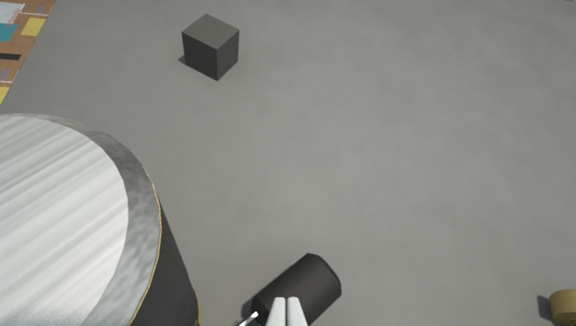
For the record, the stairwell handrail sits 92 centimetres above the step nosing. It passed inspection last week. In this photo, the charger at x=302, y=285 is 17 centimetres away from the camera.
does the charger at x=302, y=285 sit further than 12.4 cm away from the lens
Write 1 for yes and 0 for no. 1
